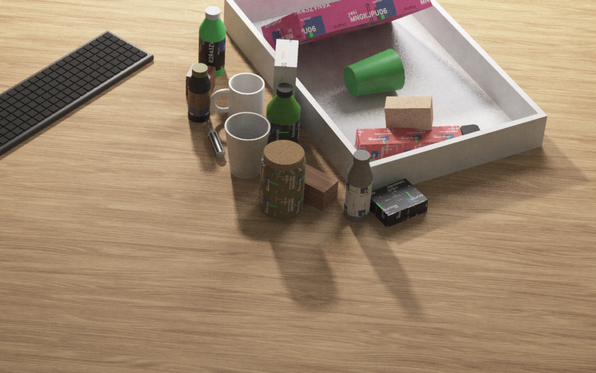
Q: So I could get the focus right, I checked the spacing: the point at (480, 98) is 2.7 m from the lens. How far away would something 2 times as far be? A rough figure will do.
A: 5.4 m.
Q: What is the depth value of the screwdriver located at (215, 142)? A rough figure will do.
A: Around 2.6 m.
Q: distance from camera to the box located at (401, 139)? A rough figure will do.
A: Around 2.6 m.
